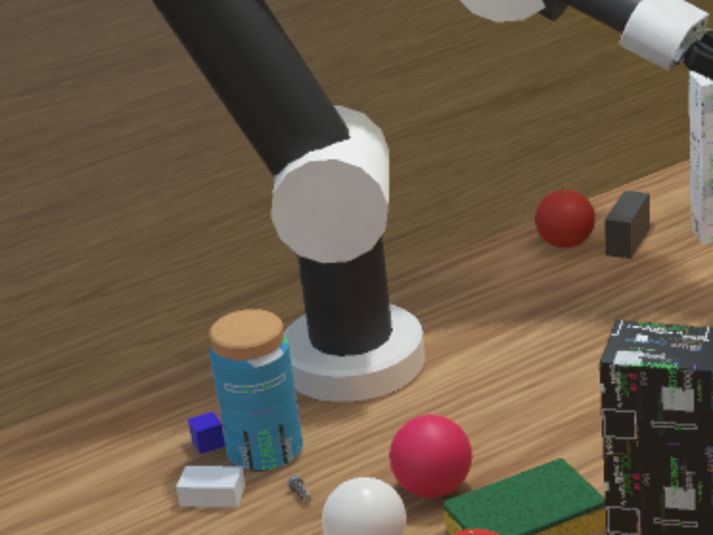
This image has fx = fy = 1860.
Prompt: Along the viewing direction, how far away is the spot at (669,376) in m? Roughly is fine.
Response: 1.3

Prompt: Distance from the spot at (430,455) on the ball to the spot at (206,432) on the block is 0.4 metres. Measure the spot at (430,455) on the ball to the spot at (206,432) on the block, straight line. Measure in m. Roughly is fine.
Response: 0.4

